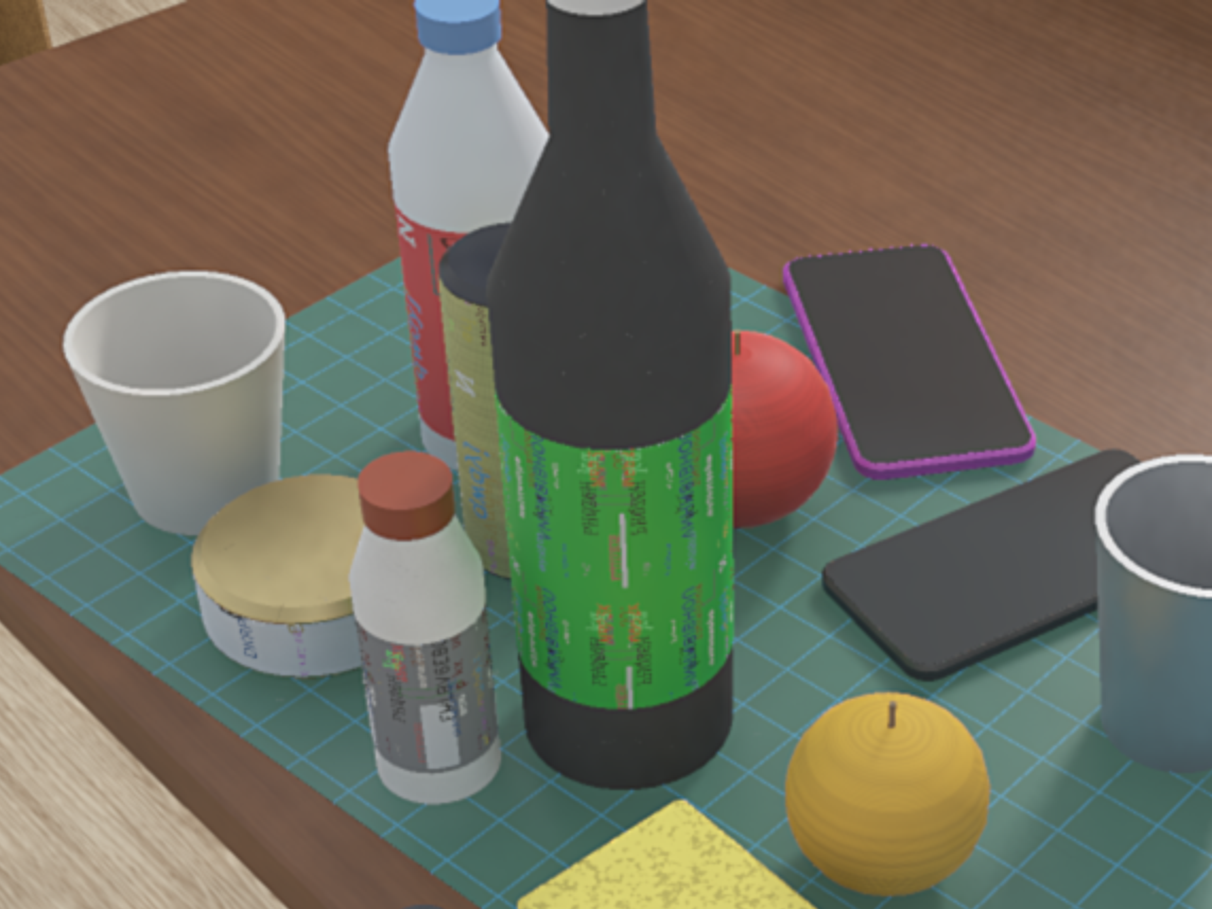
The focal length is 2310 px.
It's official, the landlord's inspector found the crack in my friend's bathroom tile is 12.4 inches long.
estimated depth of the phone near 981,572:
35.1 inches.
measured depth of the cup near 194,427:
34.2 inches.
